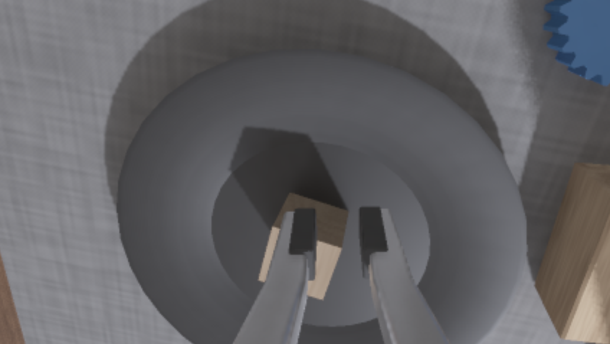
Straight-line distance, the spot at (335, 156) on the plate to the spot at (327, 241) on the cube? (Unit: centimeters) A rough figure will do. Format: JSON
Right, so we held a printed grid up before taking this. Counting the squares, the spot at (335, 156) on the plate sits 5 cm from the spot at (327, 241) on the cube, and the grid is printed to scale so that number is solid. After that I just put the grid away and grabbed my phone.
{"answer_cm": 5}
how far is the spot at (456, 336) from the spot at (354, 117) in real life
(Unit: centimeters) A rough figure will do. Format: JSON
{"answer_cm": 16}
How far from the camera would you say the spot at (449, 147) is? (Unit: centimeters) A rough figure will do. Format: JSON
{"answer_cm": 20}
